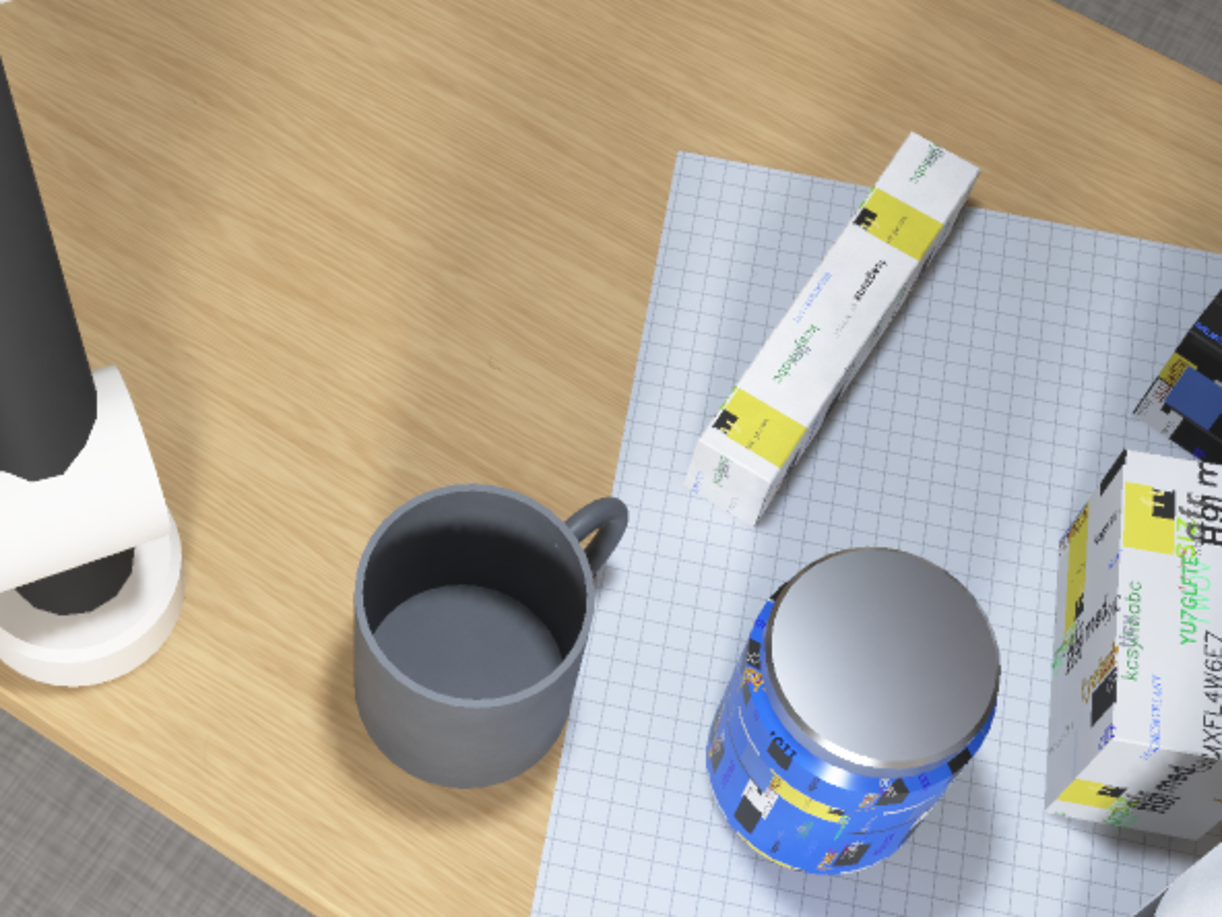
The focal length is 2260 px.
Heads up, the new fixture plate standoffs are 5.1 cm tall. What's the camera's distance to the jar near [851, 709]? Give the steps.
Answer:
Physical size ≈ 8.5 cm
Endpoints: (747, 641), (955, 780)
Size in pixels = √((955 - 747)² + (780 - 641)²) = 250 px
Depth = focal length × physical size / size in pixels = 2260 × 8.5 / 250 = 76.8 cm
